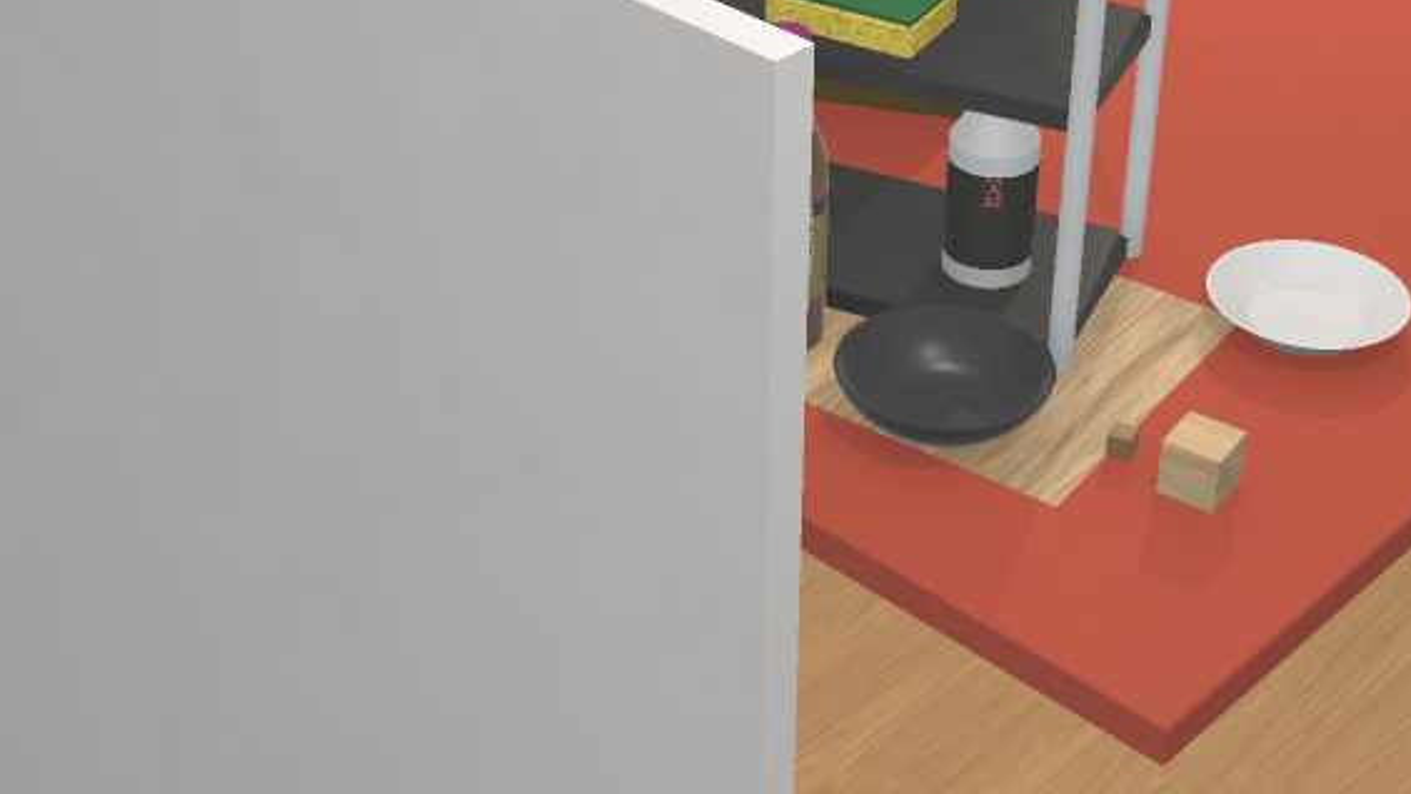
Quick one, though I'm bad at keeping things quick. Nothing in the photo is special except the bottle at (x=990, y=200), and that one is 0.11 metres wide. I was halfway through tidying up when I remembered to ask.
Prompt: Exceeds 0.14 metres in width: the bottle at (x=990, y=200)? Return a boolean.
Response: false

